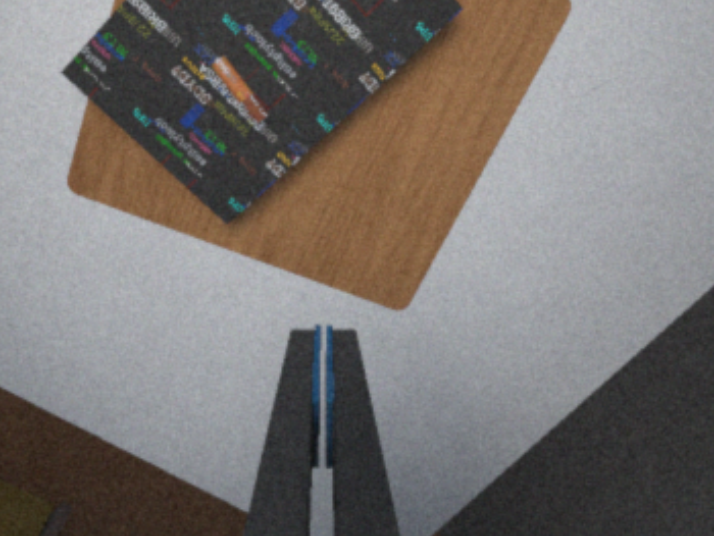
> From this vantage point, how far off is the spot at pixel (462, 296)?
About 15.2 inches from the camera.
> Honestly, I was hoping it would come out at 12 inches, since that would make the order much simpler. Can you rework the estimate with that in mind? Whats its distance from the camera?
It's 15.2 inches away.
